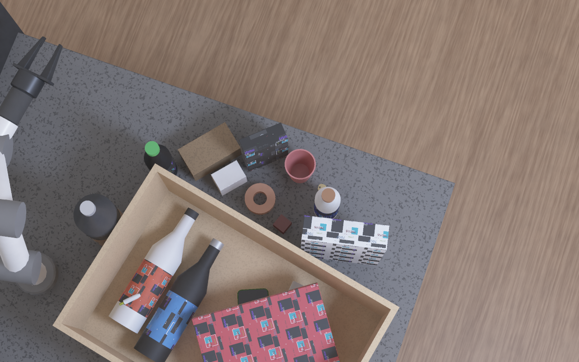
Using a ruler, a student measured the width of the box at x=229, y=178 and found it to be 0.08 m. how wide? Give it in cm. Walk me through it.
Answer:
True span = 8.0 cm, as given
No estimate is needed, so the answer is 8.0 cm.
